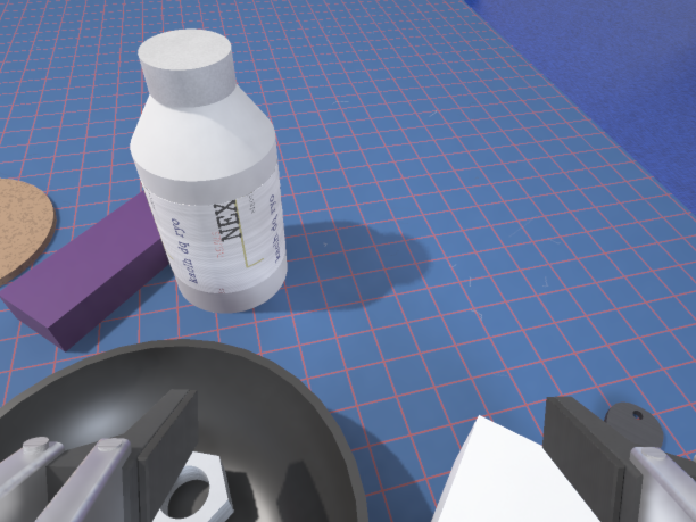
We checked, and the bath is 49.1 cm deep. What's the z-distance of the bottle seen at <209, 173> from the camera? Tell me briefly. Close to 17.1 cm.
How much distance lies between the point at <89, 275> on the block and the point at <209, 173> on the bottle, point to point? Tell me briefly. Looks like 8.9 cm.
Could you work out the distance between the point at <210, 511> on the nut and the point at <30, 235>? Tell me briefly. roughly 17.9 cm
